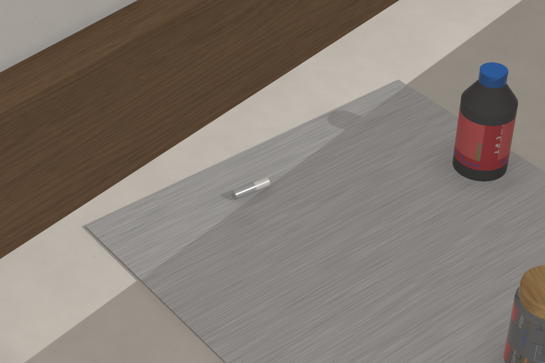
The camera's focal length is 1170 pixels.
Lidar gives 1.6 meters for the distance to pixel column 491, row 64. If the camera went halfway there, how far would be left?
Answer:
0.8 meters
